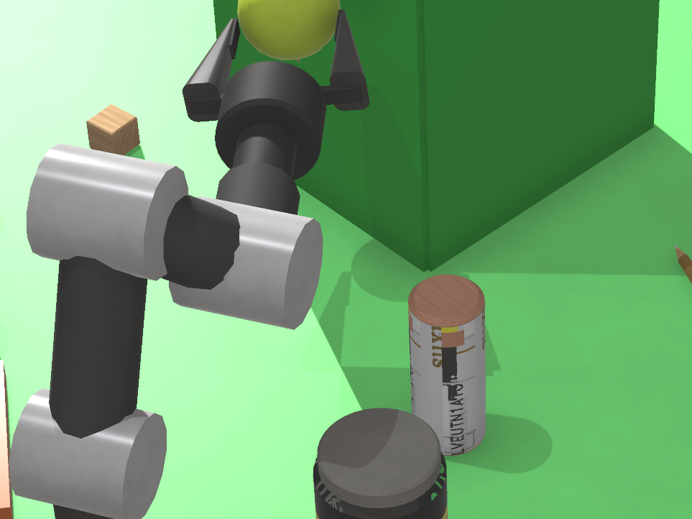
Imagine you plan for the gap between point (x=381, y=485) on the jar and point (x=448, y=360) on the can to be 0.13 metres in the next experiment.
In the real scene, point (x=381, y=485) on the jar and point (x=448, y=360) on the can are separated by 0.16 metres, point to point.
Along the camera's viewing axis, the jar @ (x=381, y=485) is 1.71 metres out.
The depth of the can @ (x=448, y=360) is 1.85 metres.
